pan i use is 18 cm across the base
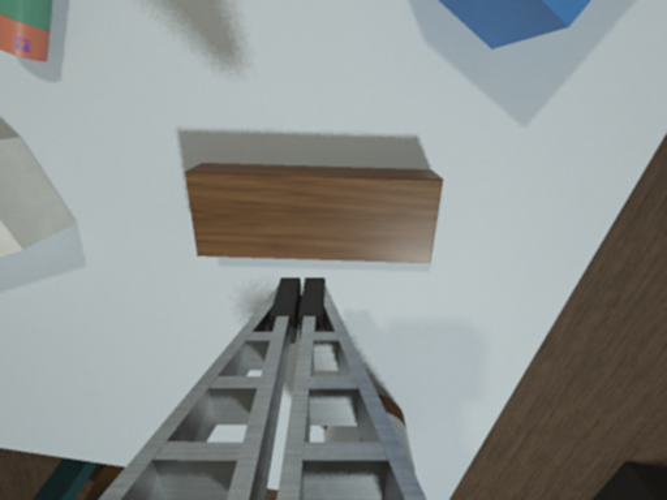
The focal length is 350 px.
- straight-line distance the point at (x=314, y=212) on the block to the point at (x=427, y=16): 10.7 cm.
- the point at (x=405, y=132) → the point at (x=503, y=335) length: 15.5 cm.
